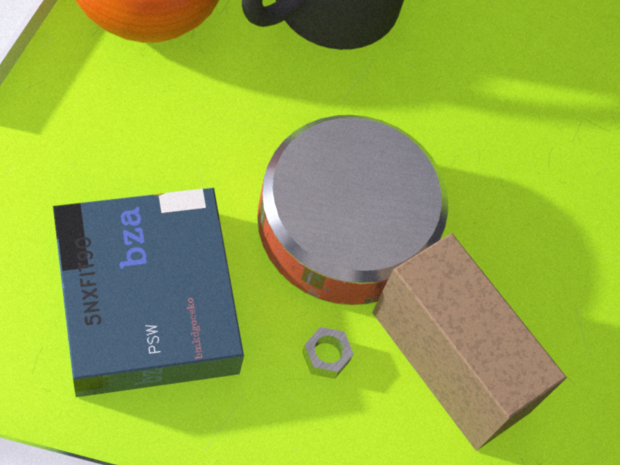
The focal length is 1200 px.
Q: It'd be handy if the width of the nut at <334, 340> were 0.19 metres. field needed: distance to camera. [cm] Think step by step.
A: Real span ≈ 2.2 cm
Endpoints: (303, 348), (351, 357)
Apparent span = √((351 − 303)² + (357 − 348)²) = 49 px
Depth = focal length × real span / apparent span = 1200 × 2.2 / 49 = 53.9 cm
